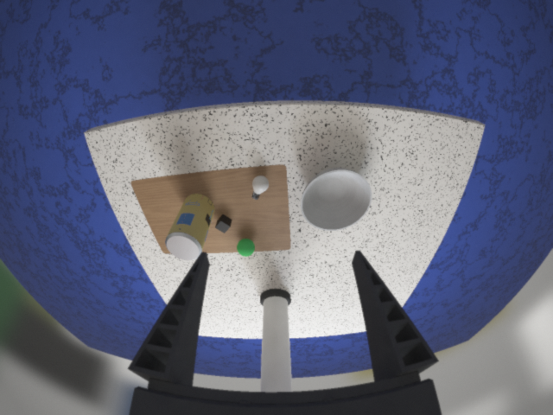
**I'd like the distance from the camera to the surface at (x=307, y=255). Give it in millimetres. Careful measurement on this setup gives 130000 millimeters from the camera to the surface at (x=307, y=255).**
Roughly 557 millimeters. The 130000 millimeters figure must have the wrong number or unit.

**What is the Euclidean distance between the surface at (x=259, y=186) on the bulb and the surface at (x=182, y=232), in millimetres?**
152 millimeters

